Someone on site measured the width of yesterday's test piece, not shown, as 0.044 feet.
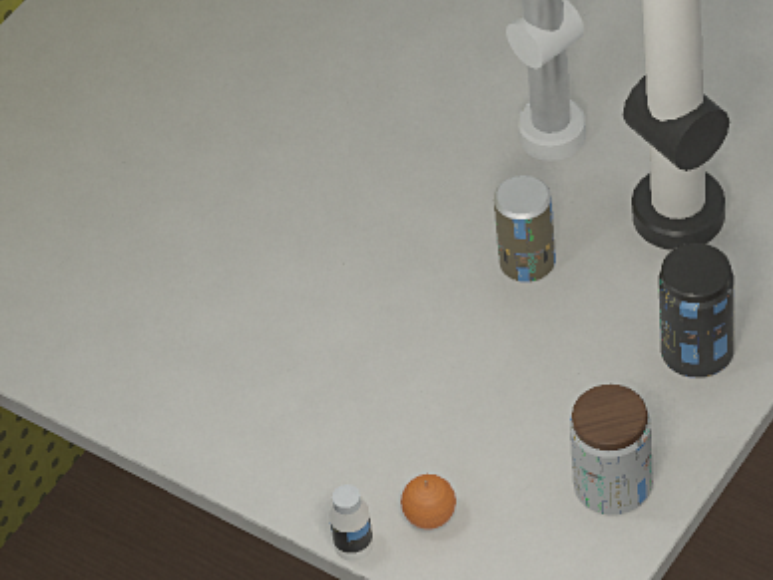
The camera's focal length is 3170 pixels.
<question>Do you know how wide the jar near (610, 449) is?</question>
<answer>0.3 feet.</answer>
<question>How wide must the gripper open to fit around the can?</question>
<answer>0.2 feet.</answer>
